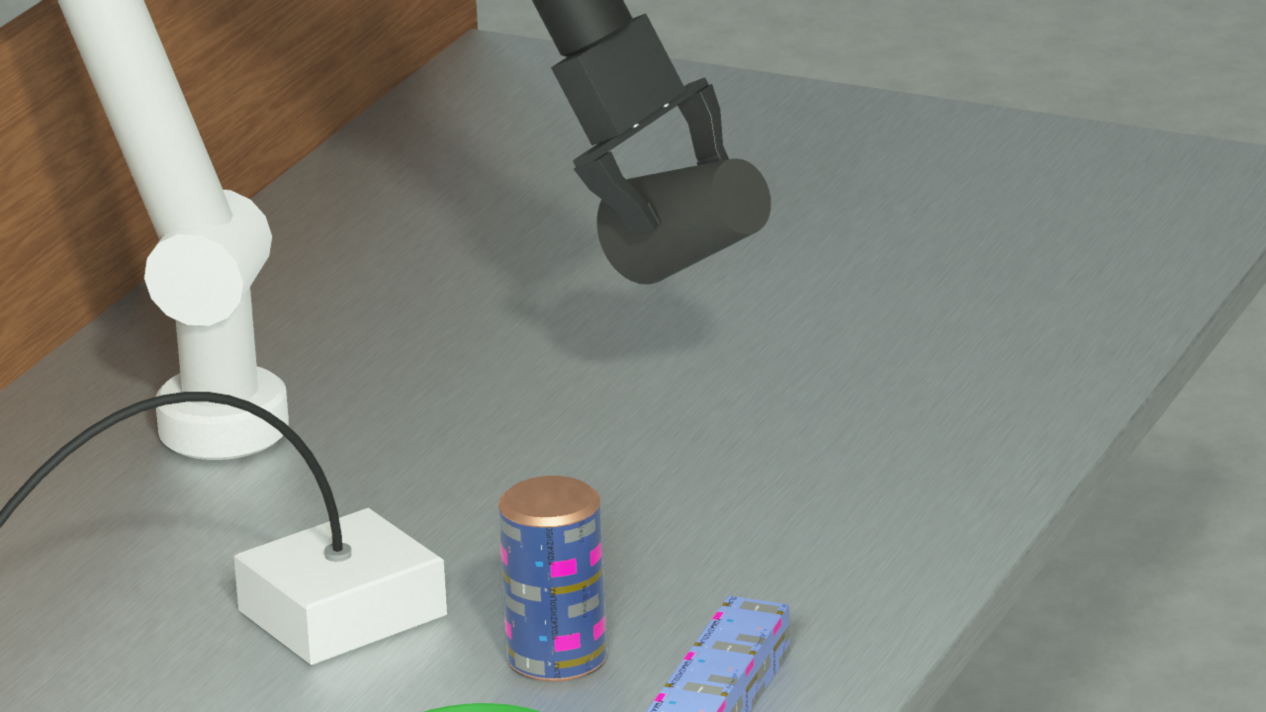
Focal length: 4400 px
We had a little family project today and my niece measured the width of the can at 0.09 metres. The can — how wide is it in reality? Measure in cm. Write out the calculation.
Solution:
Actual size = 9.0 cm (as stated)
Answer: 9.0 cm
